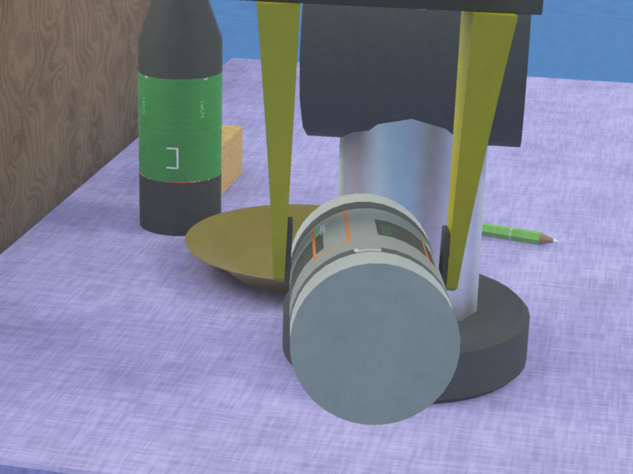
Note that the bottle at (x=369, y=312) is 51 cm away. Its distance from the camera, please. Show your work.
Distance = 51.0 cm (your figure)
There's nothing to calculate: the depth is 51.0 cm.
